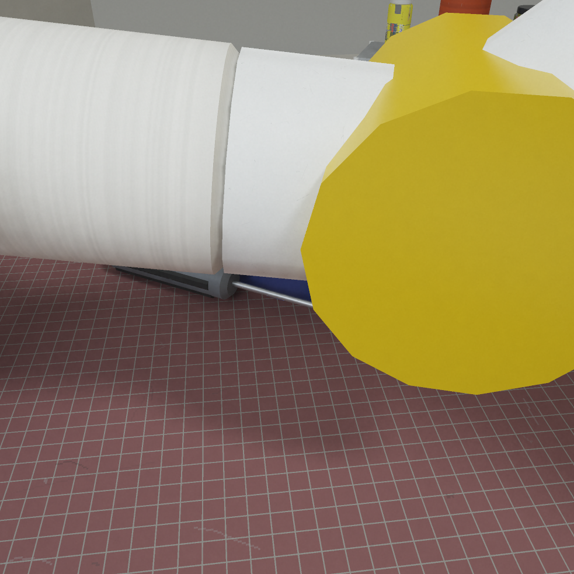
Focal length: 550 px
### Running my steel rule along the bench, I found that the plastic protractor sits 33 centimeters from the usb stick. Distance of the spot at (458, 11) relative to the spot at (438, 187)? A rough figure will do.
23 centimeters

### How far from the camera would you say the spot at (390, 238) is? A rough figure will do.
13 centimeters

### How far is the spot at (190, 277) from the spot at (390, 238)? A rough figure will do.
18 centimeters

